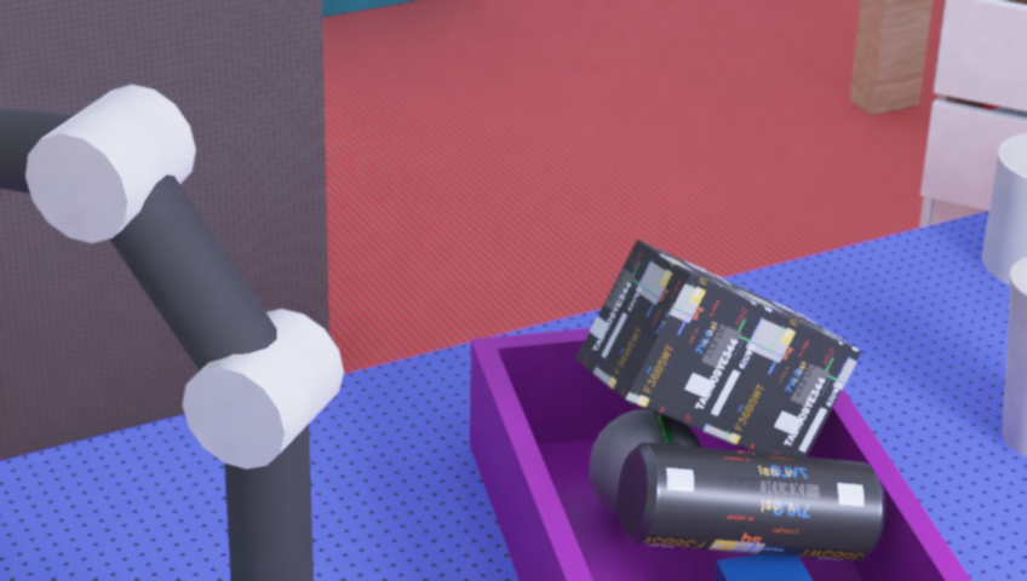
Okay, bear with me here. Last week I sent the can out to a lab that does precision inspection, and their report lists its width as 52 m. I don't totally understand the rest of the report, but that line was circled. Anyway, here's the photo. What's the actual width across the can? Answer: Roughly 52 mm. The 52 m figure must have the wrong number or unit.
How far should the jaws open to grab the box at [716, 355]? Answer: About 79 mm.
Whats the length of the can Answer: About 140 mm, I think.
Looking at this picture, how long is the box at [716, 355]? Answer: Roughly 140 mm.
